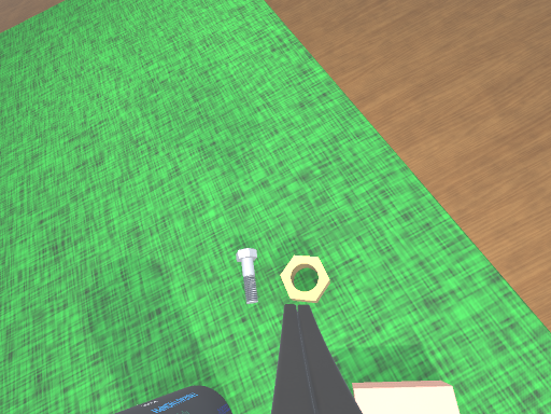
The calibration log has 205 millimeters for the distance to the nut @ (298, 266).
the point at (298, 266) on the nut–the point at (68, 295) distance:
204 millimeters.
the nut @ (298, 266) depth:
205 millimeters.
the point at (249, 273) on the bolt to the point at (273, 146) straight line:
122 millimeters.
